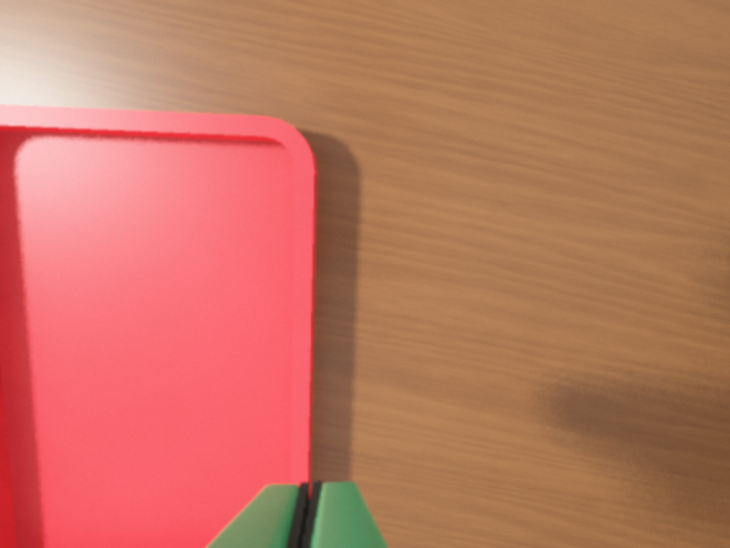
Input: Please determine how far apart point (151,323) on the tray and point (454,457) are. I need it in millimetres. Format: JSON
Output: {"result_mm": 132}
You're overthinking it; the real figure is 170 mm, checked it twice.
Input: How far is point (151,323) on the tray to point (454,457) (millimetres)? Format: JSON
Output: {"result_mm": 170}
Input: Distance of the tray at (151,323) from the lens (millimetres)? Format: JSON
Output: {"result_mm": 243}
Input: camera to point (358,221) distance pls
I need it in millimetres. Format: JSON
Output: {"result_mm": 242}
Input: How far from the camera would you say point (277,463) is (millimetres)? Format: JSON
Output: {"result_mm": 258}
